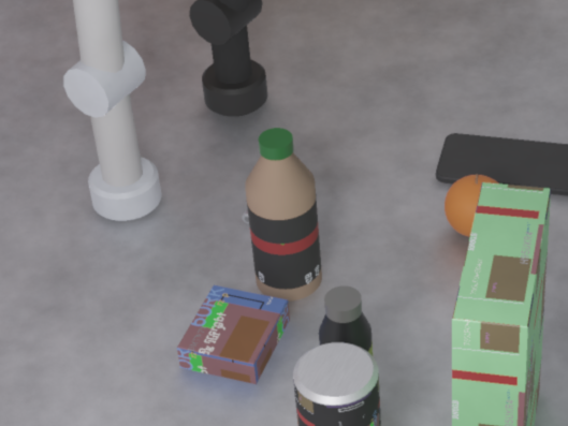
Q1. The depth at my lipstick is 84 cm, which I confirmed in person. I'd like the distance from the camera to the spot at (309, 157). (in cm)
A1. about 157 cm

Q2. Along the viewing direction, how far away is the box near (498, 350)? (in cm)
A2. about 106.4 cm

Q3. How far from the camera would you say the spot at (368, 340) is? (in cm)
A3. about 124.2 cm

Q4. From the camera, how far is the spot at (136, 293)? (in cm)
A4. about 143 cm

